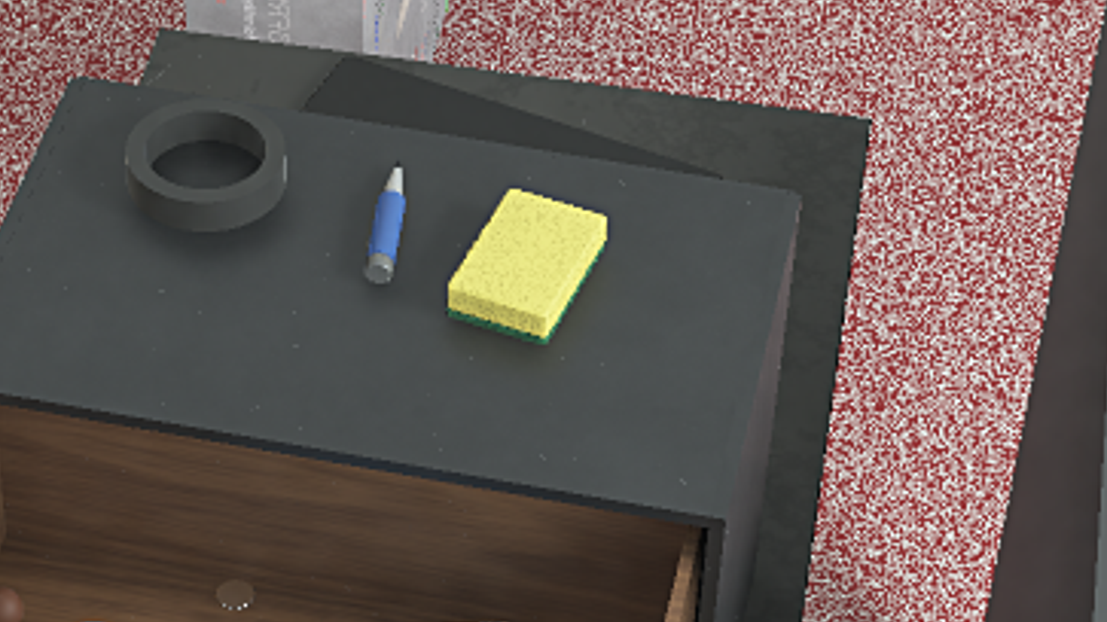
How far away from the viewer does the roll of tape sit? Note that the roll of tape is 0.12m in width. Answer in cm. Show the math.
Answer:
Real size ≈ 12.0 cm (your figure)
Edge pixels: (126, 164), (285, 164)
Size in pixels = 285 - 126 = 159 px
Focal length ≈ 3540 px
Depth = focal length * real size / size in pixels = 3540 * 12.0 / 159 = 267.2 cm
